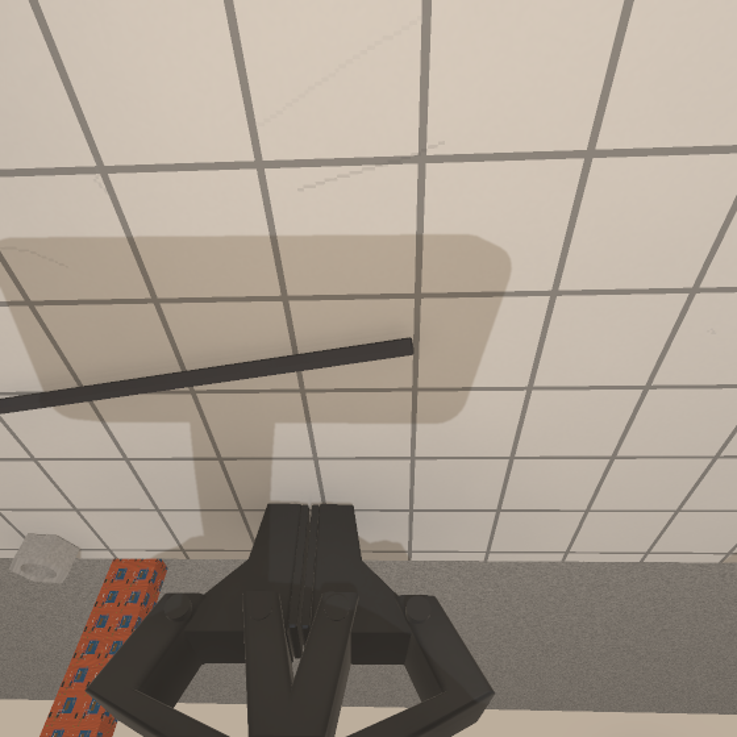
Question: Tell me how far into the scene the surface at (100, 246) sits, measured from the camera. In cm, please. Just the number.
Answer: 6.9

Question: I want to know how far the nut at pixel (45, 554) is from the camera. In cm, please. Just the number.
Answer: 12.2

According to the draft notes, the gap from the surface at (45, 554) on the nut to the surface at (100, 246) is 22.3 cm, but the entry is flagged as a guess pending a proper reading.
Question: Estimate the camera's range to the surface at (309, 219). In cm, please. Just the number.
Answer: 6.5

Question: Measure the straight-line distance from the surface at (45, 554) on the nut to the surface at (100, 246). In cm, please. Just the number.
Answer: 9.3

